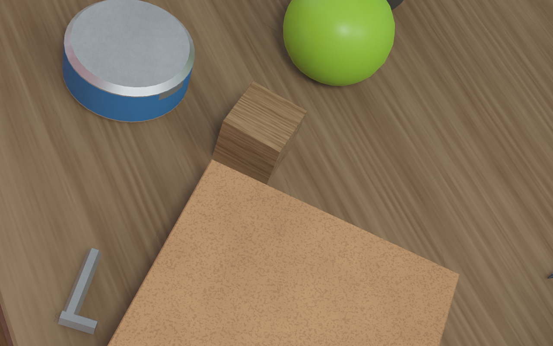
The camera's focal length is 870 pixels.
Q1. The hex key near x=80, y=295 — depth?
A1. 48.9 cm

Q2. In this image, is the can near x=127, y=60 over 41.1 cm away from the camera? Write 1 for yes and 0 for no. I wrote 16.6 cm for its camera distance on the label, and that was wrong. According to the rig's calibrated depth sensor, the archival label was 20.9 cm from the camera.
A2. 1

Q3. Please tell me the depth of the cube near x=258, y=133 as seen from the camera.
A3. 54.1 cm

